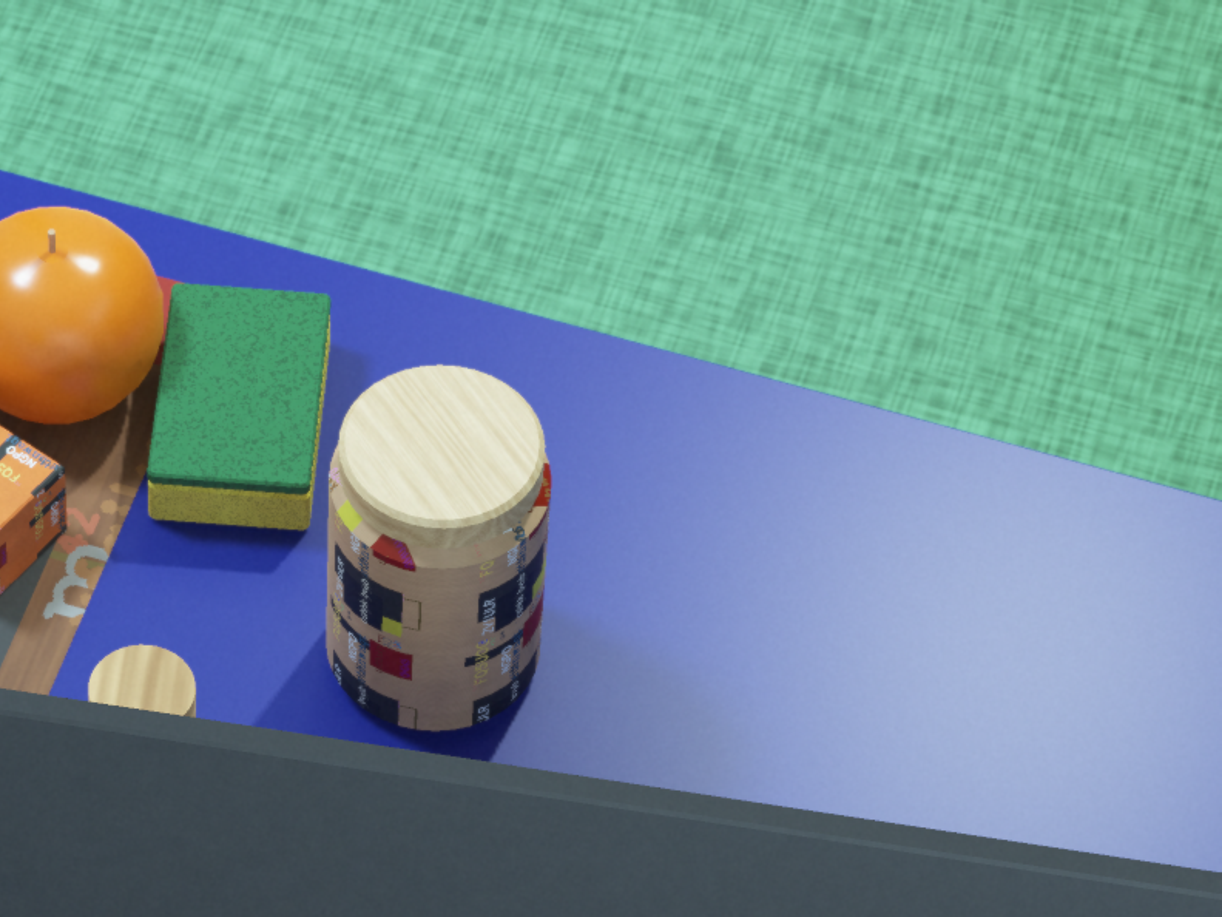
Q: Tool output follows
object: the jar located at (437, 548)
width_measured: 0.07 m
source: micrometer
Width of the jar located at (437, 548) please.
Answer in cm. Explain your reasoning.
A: Real size ~ 7.0 cm (as stated)
No estimate is needed, so the answer is 7.0 cm.
